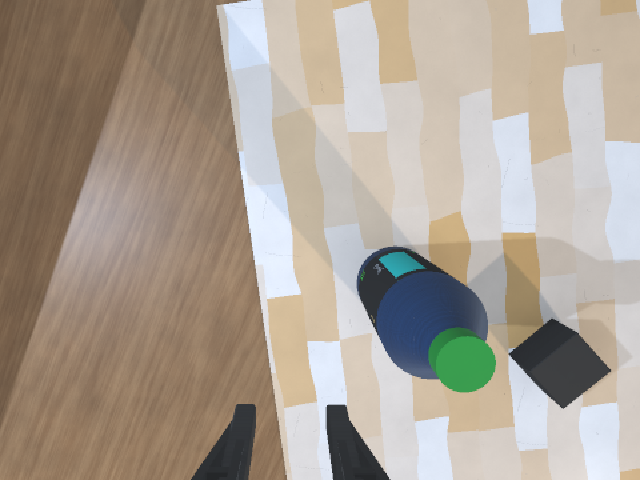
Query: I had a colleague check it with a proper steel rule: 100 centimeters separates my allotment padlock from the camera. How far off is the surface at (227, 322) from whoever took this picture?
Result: It's about 40.2 centimeters away.
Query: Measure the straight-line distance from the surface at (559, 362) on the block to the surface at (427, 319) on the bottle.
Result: approx 18.9 centimeters
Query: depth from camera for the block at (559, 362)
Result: 37.9 centimeters, roughly.
